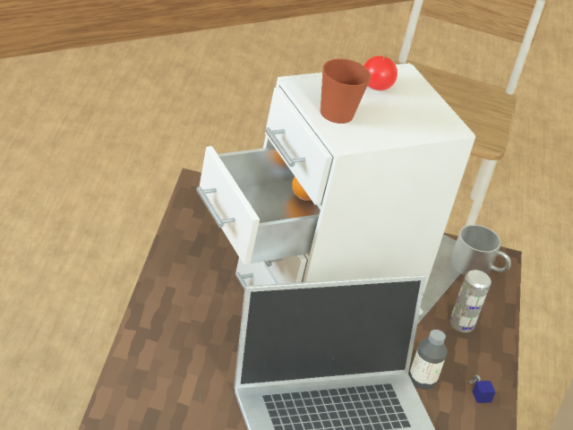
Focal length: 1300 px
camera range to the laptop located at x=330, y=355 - 2.48 m
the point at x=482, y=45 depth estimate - 5.62 m
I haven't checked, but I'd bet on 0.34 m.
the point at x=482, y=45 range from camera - 5.62 m
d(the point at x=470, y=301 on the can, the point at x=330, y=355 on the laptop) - 0.34 m
